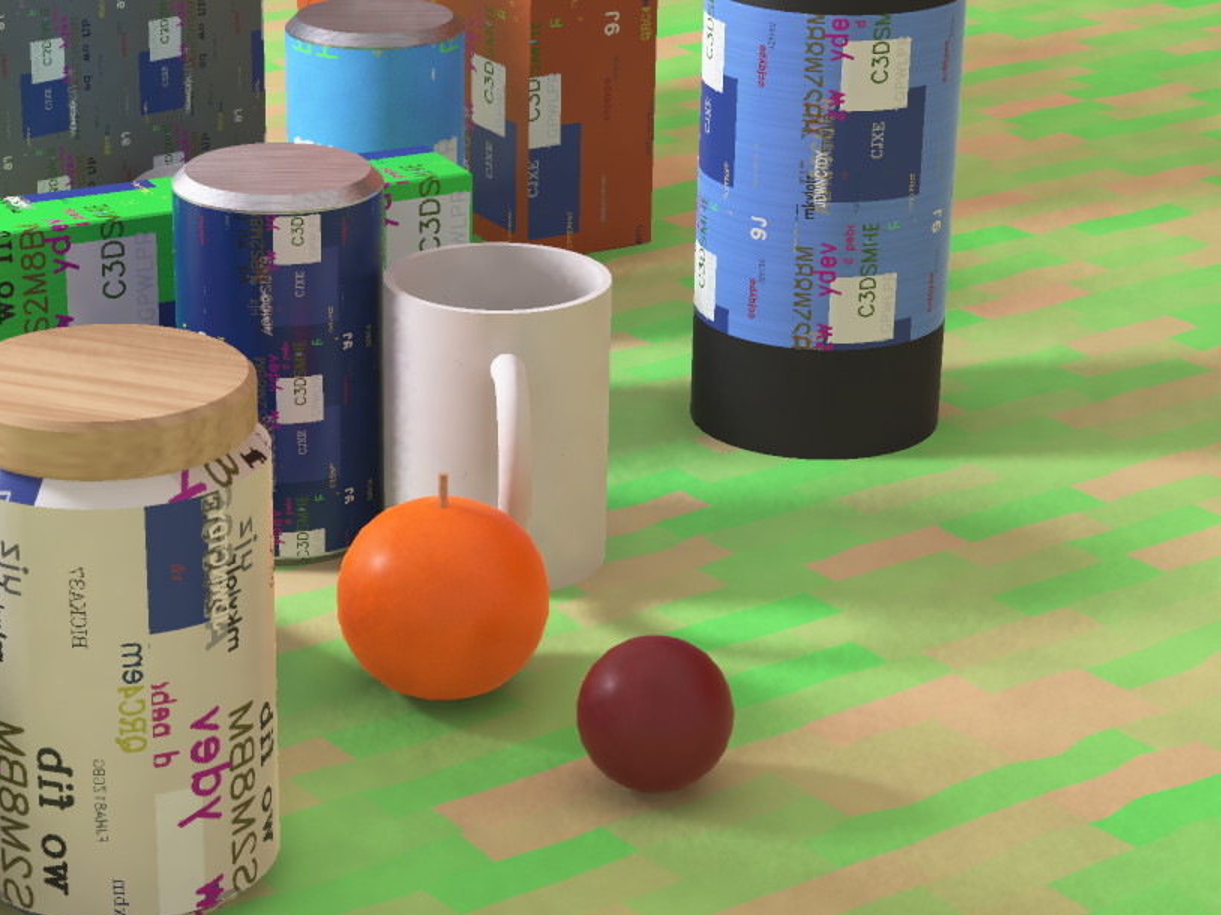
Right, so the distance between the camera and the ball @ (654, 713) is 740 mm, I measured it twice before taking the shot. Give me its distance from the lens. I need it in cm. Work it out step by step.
Depth ~ 74.0 cm (your figure)
No estimate is needed, so the answer is 74.0 cm.
